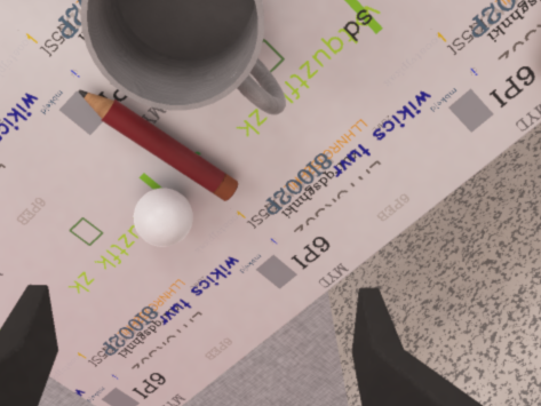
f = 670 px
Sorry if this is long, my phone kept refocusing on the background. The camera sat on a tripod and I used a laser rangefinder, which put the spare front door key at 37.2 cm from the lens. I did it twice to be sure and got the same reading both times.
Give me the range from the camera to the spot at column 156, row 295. Close to 51.2 cm.
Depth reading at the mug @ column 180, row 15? That's 40.4 cm.
